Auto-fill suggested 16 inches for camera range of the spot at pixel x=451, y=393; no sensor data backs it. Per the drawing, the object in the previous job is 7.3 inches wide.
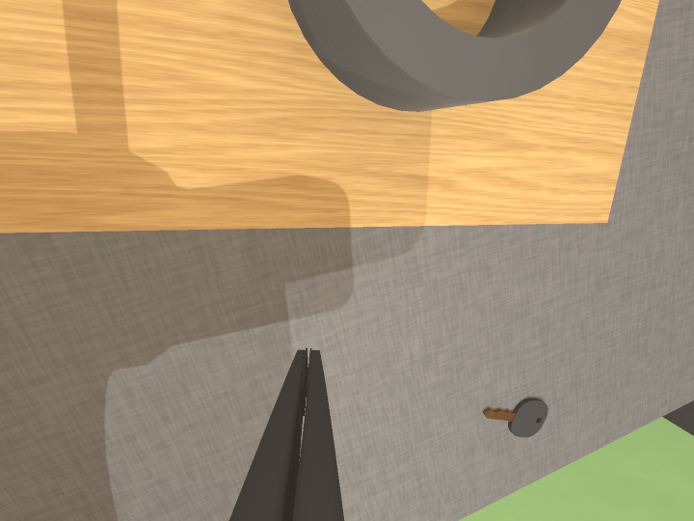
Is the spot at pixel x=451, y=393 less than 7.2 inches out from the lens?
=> No
